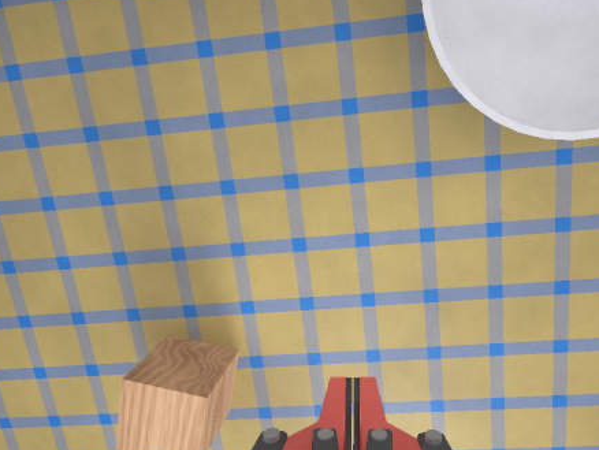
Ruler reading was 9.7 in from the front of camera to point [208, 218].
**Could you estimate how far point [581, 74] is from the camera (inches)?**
7 in

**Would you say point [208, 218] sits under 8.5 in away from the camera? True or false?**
false

